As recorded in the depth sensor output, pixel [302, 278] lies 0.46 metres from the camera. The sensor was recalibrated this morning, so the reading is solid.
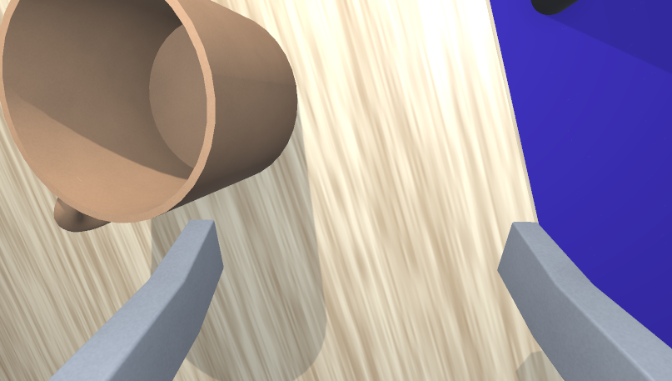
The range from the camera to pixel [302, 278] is 0.46 metres.
